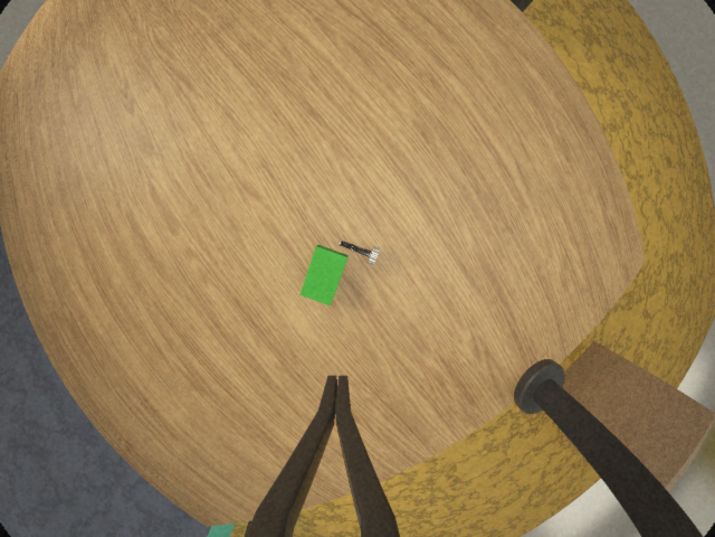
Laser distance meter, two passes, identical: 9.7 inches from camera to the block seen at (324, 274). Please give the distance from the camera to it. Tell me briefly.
Using the given value, 9.7 inches.
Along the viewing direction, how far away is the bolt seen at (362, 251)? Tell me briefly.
10 inches from the camera.
